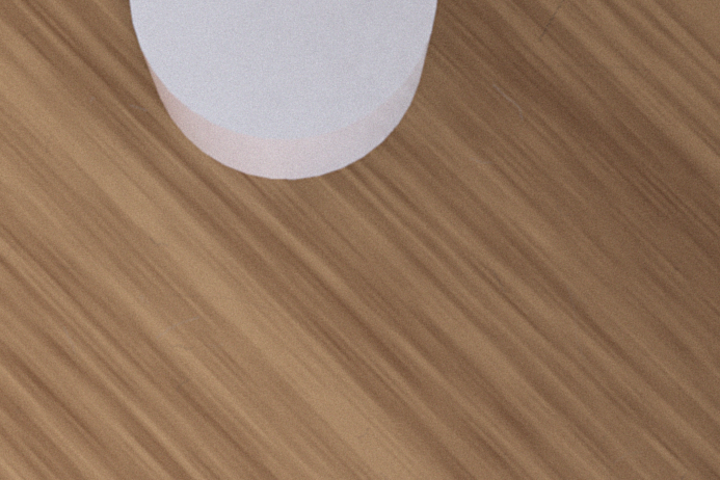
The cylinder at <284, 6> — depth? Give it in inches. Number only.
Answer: 13.6
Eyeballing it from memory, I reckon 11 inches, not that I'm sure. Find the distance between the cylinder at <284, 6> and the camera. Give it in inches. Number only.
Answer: 13.6
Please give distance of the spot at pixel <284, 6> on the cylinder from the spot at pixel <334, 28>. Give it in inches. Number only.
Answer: 0.4
